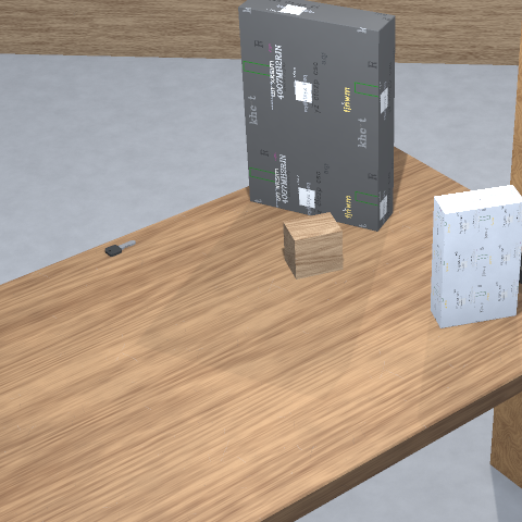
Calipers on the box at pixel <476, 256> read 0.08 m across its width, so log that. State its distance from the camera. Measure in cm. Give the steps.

Actual size ~ 8.0 cm (from the question)
Opposite edges: (432, 255), (520, 258)
Size in the image = sqrt((520 - 432)**2 + (258 - 255)**2) = 88 px
Focal length ~ 1270 px
Distance from the camera = focal length * actual size / size in the image = 1270 * 8.0 / 88 = 115.5 cm
